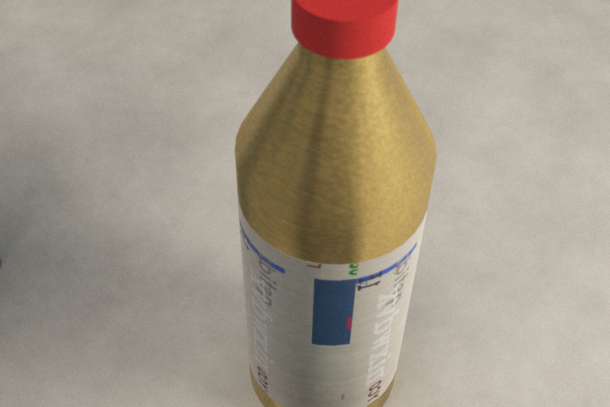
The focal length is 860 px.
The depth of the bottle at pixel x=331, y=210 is 26.1cm.
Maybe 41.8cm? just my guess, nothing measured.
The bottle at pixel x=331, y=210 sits 26.1cm from the camera.
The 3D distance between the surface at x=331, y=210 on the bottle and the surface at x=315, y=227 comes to 0.8cm.
